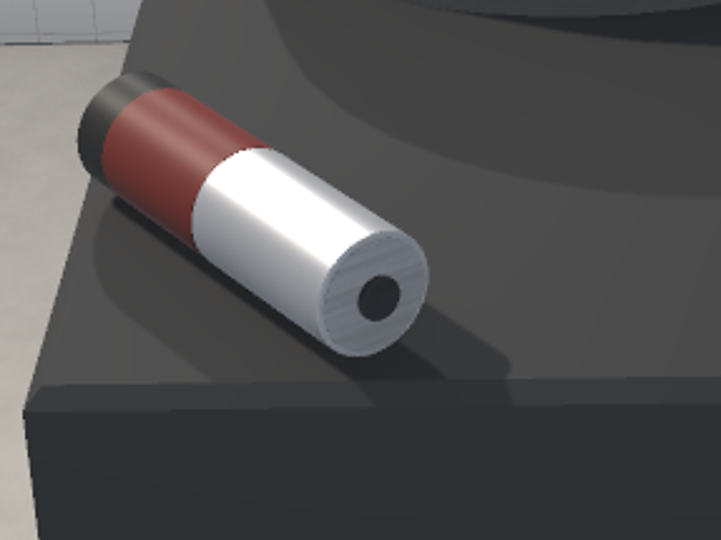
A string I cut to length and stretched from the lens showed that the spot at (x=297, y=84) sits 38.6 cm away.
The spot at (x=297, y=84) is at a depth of 38.6 cm.
